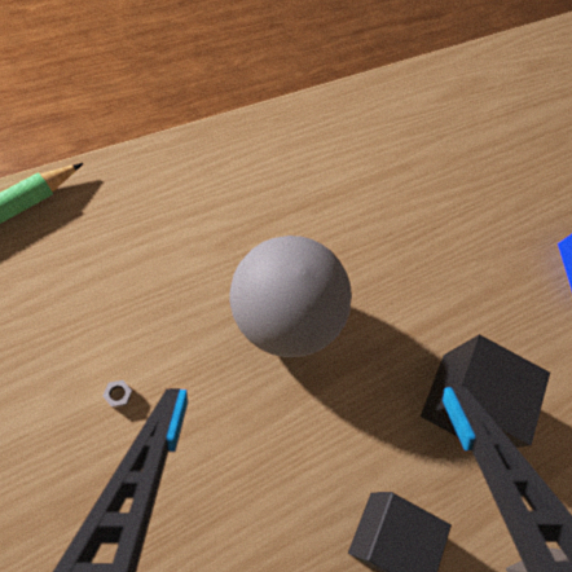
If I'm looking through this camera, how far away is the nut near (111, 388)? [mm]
~265 millimeters.
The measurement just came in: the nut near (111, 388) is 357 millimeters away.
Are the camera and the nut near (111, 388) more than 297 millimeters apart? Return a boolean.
True
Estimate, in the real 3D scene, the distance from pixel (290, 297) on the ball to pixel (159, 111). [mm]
~1733 millimeters.
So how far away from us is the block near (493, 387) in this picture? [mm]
~352 millimeters.
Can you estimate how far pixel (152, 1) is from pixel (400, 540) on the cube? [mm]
~2300 millimeters.
